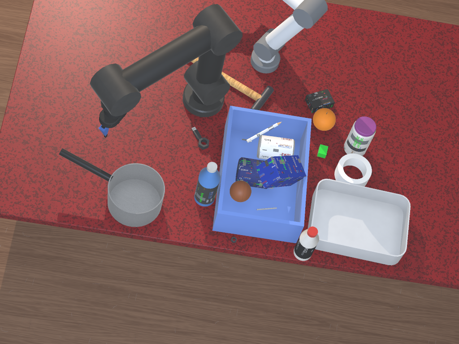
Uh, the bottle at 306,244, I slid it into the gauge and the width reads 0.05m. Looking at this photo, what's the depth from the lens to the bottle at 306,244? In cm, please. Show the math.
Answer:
Actual size = 5.0 cm (your figure)
Edges: (298, 239), (315, 247)
Size in pixels = sqrt((315 - 298)^2 + (247 - 239)^2) = 19 px
Focal length: about 1020 px
Depth = focal length * actual size / size in pixels = 1020 * 5.0 / 19 = 268.4 cm
